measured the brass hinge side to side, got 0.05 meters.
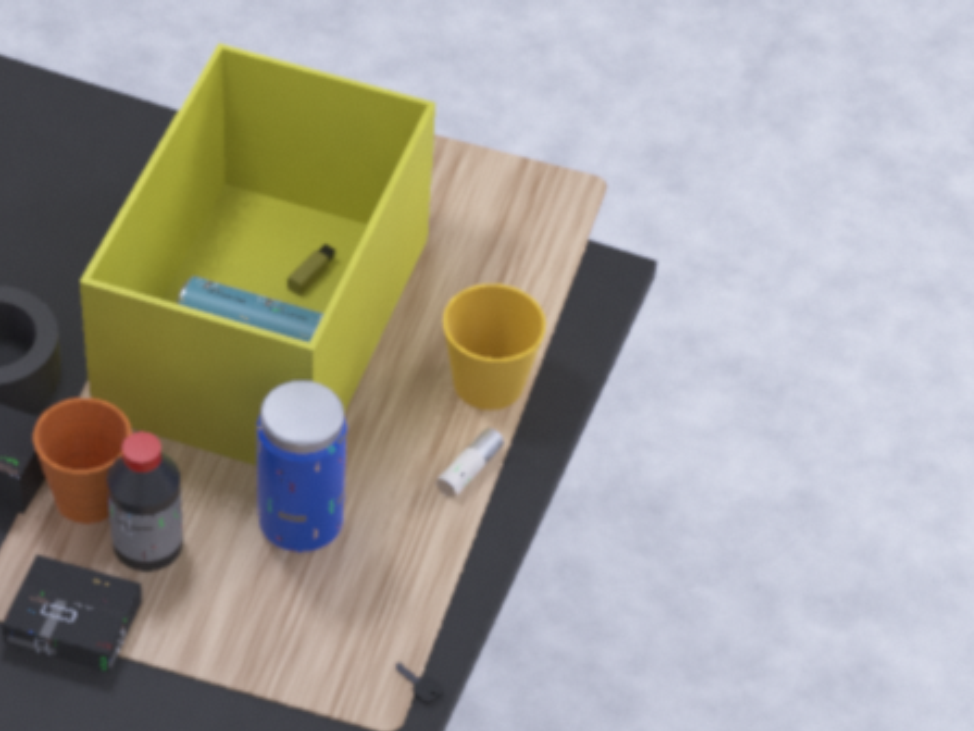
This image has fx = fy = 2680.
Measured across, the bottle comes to 0.06 meters.
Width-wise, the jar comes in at 0.07 meters.
